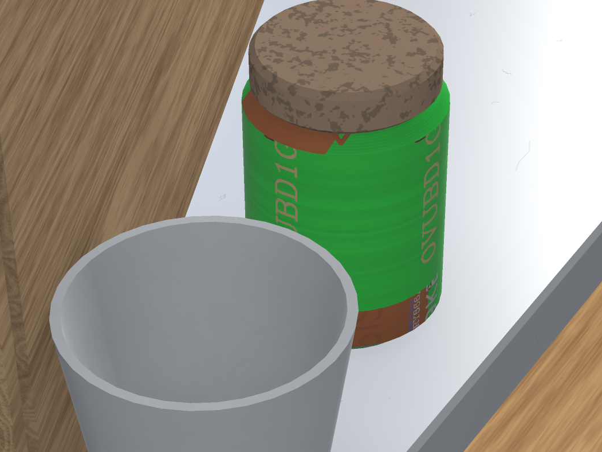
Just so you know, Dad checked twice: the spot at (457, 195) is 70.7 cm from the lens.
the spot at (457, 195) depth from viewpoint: 70.7 cm
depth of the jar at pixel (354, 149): 58.3 cm
